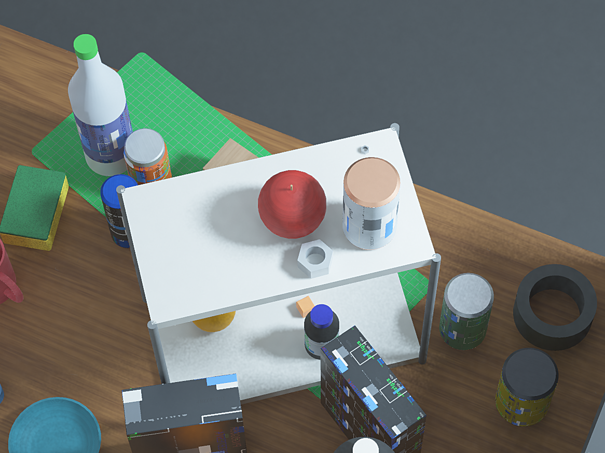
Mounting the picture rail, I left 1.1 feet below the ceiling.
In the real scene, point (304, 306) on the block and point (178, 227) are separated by 1.1 feet, point to point.
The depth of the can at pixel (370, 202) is 6.4 feet.
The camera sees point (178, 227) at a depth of 6.8 feet.
